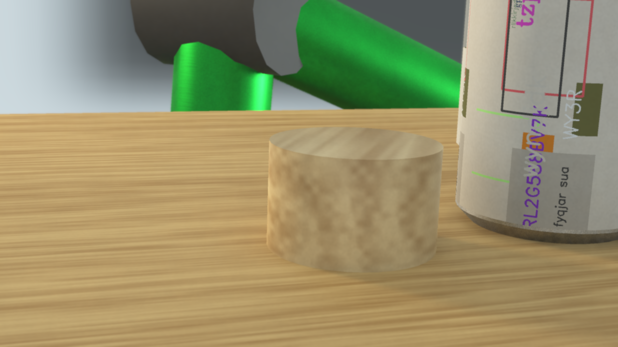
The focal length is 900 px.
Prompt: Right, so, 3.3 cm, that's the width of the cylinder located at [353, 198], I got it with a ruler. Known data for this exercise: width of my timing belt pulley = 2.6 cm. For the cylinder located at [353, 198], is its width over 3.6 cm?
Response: No.

